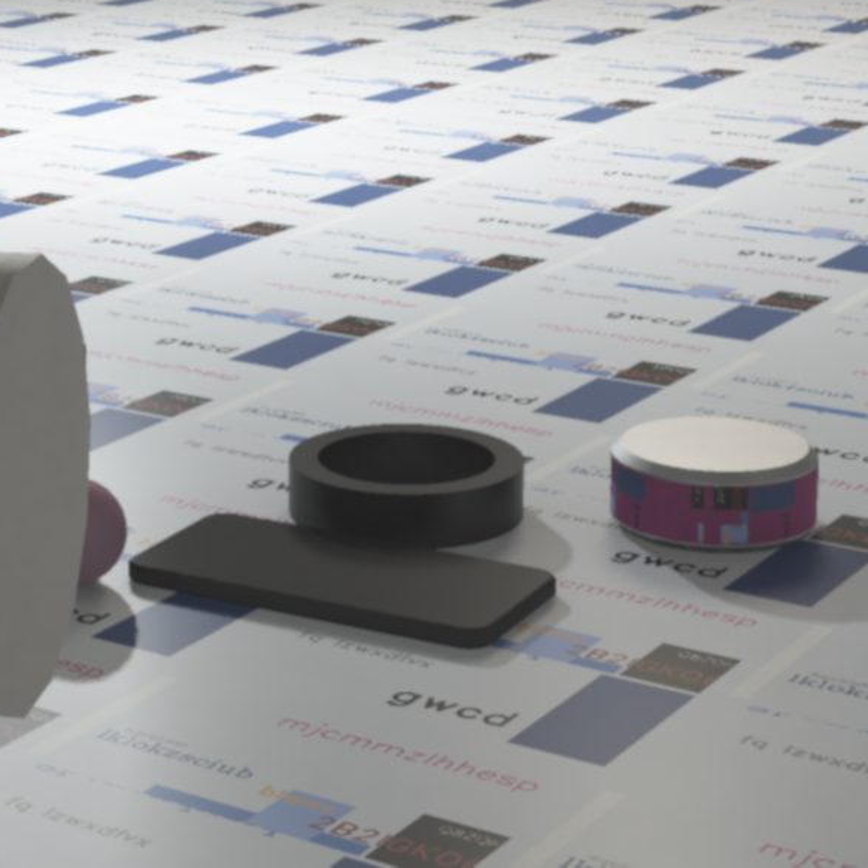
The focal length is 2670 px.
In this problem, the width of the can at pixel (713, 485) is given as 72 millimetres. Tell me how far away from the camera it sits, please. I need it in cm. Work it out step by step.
Real size ≈ 7.2 cm, as given
Opposite edges: (610, 484), (818, 484)
Apparent size = 818 − 610 = 208 px
Depth = focal length × real size ÷ apparent size = 2670 × 7.2 ÷ 208 = 92.4 cm
